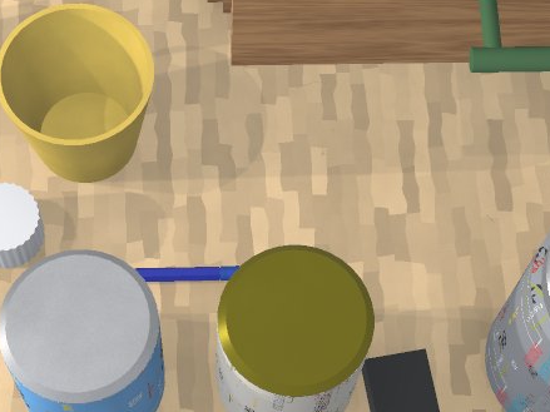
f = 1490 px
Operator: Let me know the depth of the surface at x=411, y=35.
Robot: Approximately 68.1 cm.
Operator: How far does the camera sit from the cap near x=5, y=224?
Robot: Maybe 79.2 cm.
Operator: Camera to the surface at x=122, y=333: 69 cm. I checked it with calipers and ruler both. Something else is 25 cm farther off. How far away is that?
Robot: It works out to 94 cm.
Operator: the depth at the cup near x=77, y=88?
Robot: Depth: 84.4 cm.
